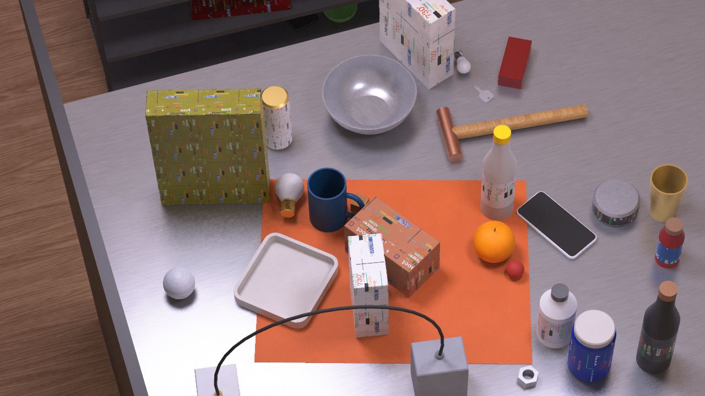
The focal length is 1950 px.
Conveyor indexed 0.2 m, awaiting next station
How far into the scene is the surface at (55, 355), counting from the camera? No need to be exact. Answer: ~4.3 m.
